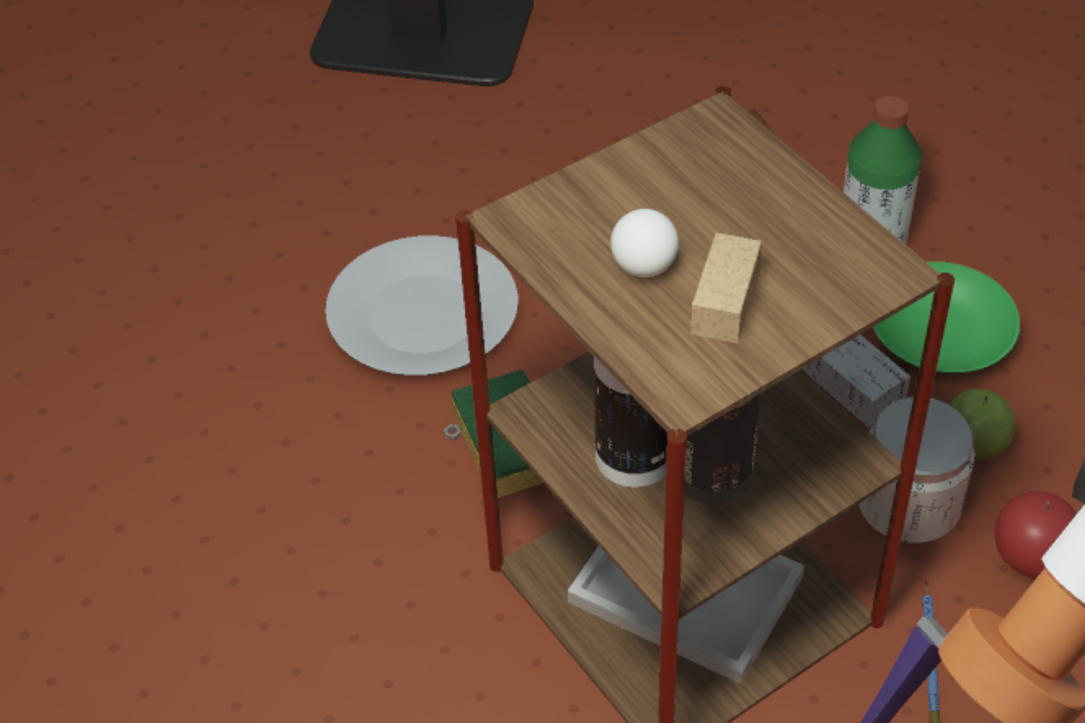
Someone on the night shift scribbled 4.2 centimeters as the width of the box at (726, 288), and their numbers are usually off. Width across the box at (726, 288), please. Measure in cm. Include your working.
Depth ≈ 104.7 cm
Opposite edges: (701, 280), (751, 295)
Apparent size = √((751 - 701)² + (295 - 280)²) = 52 px
Focal length ≈ 1720 px
True size = depth × apparent size / focal length = 104.7 × 52 / 1720 = 3.2 cm
